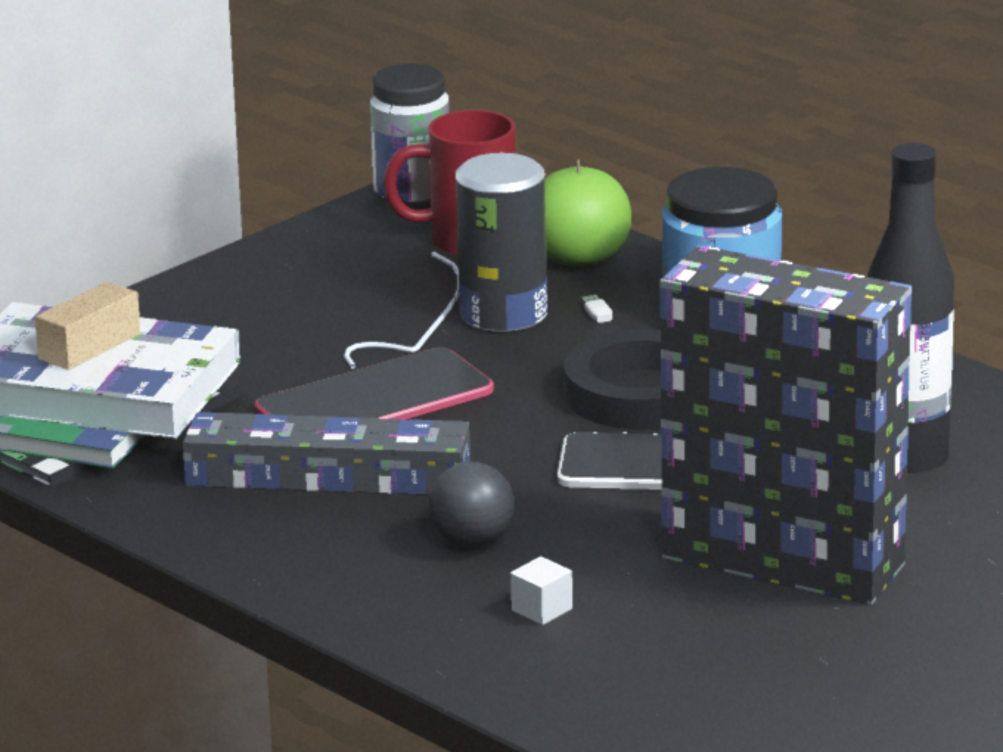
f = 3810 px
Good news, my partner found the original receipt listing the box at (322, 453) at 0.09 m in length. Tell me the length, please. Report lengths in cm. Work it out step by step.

Physical size = 9.0 cm (as stated)
No estimate is needed, so the answer is 9.0 cm.
